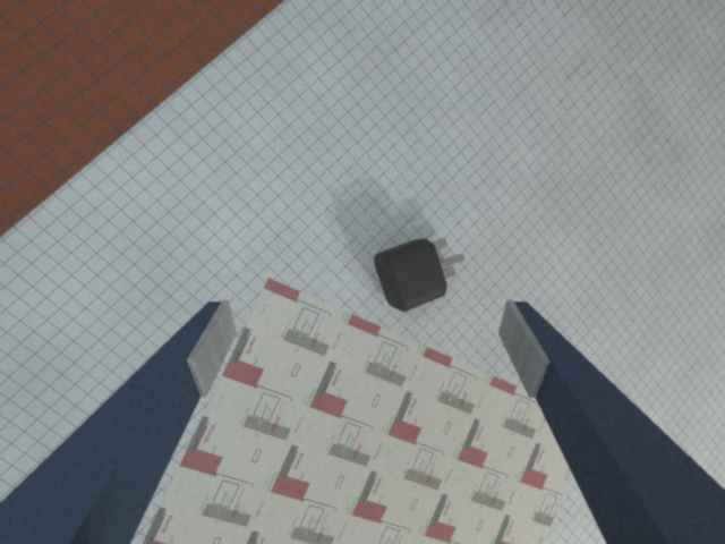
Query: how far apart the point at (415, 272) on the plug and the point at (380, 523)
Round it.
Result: approx 8 inches
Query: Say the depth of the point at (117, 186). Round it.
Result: Its depth is about 8 inches.
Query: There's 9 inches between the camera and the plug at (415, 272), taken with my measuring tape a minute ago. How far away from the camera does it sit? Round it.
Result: 9 inches.
